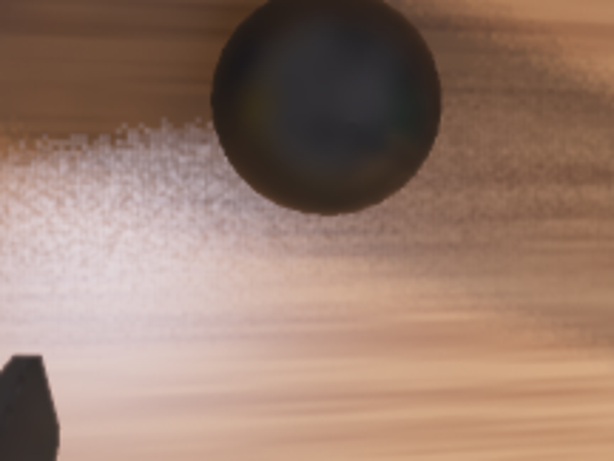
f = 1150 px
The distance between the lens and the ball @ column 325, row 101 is 18 centimetres.
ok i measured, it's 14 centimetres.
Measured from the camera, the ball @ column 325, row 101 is 14 centimetres away.
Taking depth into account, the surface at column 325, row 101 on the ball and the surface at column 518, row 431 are 8 centimetres apart.
